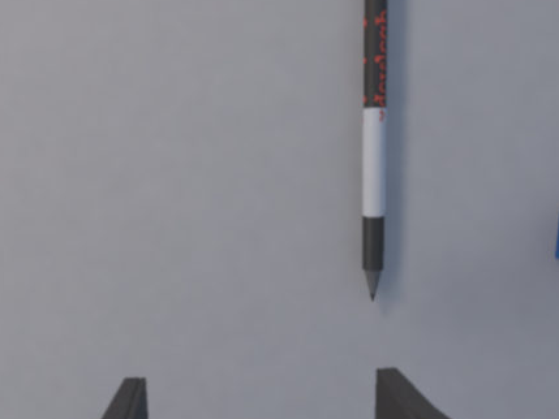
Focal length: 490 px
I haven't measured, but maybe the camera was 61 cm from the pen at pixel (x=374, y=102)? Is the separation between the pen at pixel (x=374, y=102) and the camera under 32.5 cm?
yep

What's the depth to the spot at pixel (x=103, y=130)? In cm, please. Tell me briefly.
Somewhere near 18.7 cm.

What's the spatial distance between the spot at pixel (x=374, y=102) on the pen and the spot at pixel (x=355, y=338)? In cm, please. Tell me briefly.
Roughly 9.8 cm in a straight line.

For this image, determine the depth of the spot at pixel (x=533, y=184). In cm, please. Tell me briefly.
About 21.3 cm.

